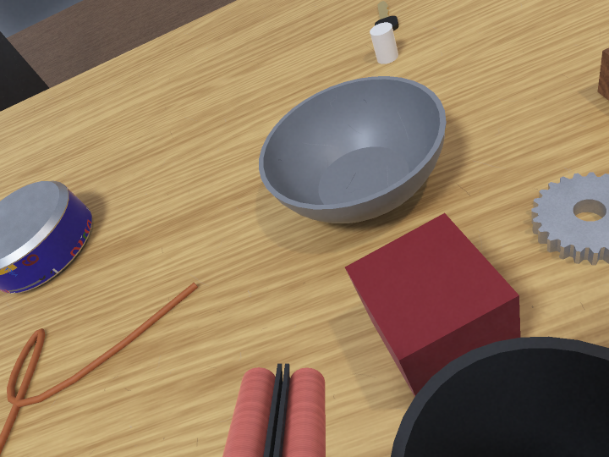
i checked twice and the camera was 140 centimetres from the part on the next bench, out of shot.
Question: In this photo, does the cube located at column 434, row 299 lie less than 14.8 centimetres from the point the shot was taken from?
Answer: No.

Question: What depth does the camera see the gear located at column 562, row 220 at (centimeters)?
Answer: Around 21.9 centimetres.

